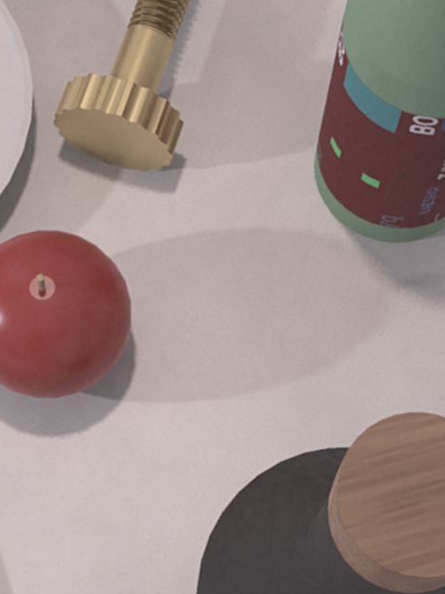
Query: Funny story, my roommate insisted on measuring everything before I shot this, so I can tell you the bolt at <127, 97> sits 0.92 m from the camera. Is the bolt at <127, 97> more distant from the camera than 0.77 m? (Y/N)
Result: Y
